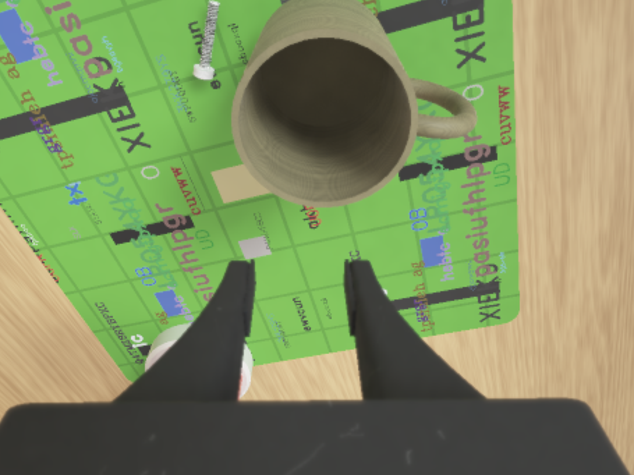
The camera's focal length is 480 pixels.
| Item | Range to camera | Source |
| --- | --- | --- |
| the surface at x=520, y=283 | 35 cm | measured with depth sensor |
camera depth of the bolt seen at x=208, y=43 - 25 cm
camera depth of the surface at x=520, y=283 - 35 cm
